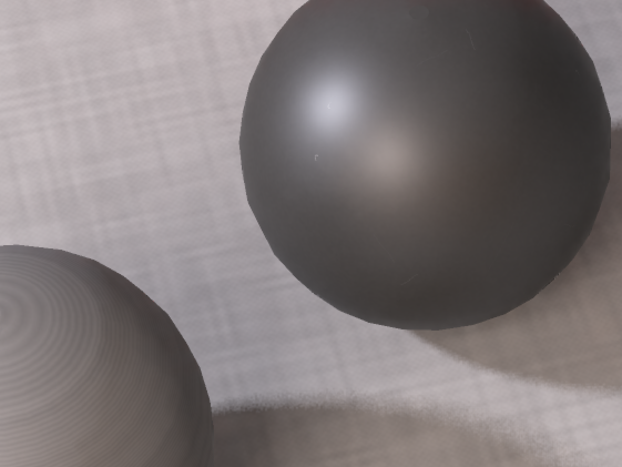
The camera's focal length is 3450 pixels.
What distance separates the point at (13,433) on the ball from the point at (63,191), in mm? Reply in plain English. The segment joining the point at (13,433) on the ball and the point at (63,191) has a length of 104mm.
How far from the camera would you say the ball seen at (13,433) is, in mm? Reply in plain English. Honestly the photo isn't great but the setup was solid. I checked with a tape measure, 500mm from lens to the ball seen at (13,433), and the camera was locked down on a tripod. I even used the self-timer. Relative to the camera, the ball seen at (13,433) sits at a depth of 500mm.
